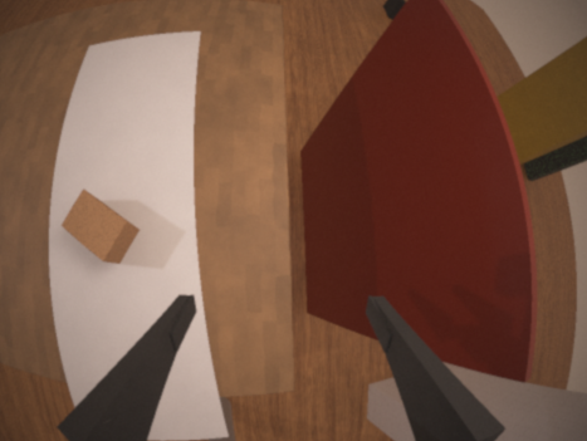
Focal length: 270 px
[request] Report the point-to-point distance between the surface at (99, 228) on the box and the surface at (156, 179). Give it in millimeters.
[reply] I'd say 106 mm.
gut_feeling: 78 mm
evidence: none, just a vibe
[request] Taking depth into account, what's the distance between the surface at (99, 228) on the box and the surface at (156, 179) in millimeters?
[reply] Roughly 106 mm in a straight line.
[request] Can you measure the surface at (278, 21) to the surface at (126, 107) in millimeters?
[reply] ~341 mm
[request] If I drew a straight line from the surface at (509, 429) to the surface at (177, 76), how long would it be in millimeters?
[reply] Roughly 1259 mm in a straight line.
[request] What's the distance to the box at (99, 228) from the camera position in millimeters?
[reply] Roughly 241 mm from the viewpoint.
